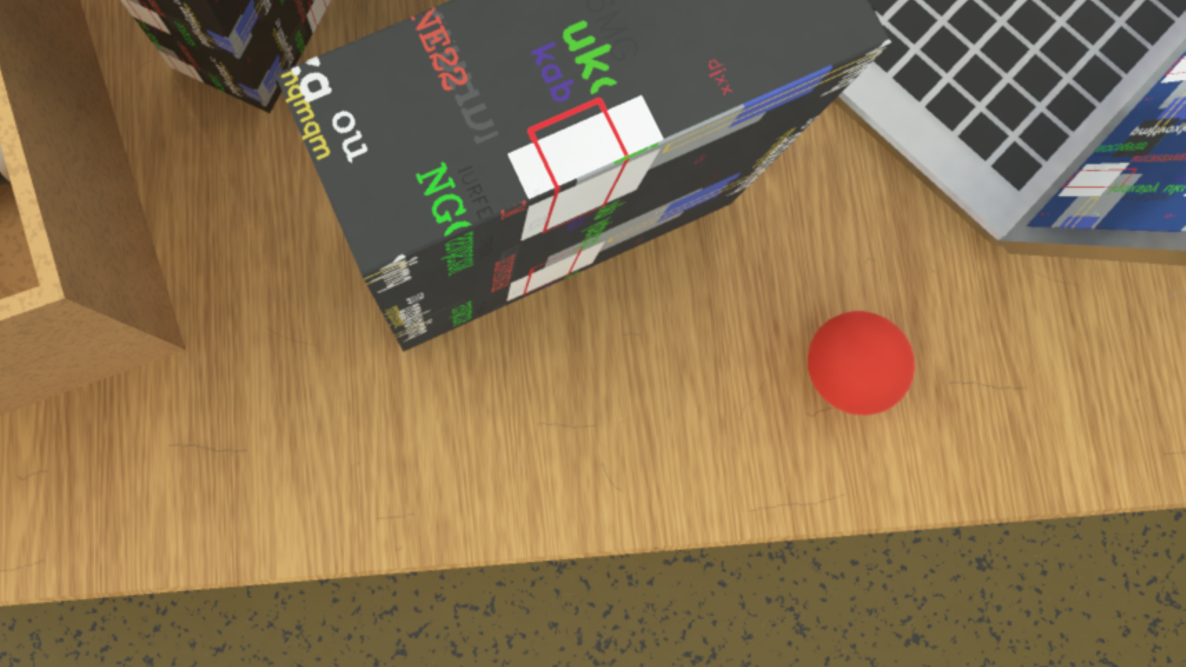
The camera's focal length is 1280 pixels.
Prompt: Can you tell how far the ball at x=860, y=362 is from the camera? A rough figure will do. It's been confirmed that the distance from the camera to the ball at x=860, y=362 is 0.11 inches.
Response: That 0.11 inches doesn't fit this picture. I'd estimate 20 inches.

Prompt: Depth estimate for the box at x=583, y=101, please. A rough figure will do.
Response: Approx. 14 inches.

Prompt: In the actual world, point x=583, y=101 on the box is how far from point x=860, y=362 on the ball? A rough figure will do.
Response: Approx. 9 inches.

